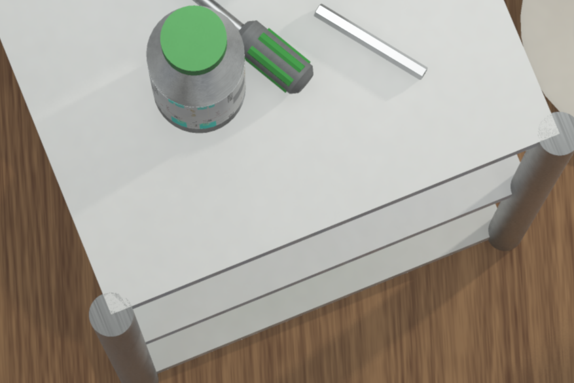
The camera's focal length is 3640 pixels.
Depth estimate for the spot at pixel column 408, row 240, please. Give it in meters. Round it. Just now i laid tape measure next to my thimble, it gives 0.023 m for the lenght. 2.2
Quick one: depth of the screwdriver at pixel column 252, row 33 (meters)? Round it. 1.8
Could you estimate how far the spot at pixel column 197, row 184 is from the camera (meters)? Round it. 1.8
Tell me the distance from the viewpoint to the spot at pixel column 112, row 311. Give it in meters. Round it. 1.8
